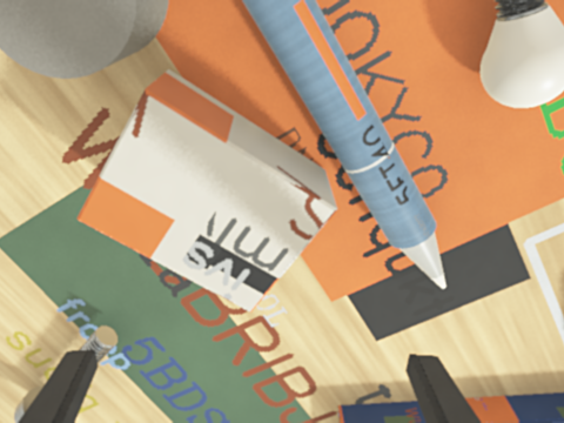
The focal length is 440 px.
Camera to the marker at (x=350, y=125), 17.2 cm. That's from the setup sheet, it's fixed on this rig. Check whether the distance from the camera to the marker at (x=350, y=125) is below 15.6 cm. No
